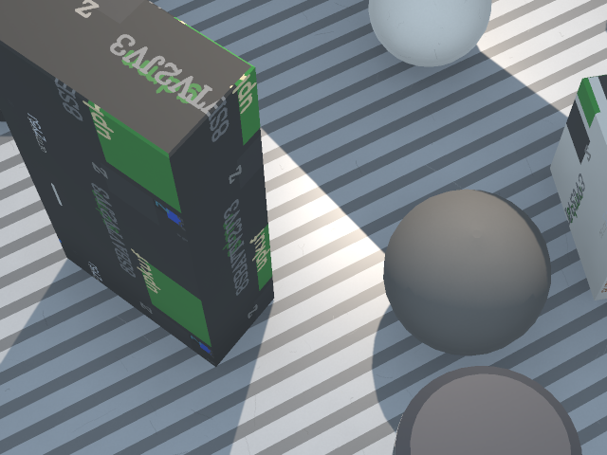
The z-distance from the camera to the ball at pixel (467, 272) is 0.418 m.
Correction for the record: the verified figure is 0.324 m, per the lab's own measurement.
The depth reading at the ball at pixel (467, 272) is 0.324 m.
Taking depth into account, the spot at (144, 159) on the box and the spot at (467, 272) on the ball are 0.11 m apart.
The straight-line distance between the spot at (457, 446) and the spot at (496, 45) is 0.216 m.
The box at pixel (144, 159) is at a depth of 0.258 m.
